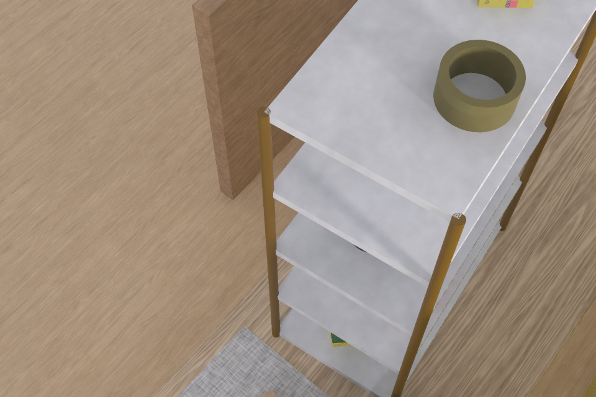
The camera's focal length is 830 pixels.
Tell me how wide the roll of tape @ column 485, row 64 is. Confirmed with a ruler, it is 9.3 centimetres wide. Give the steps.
Real size = 9.3 cm, as given
So the width is 9.3 cm.
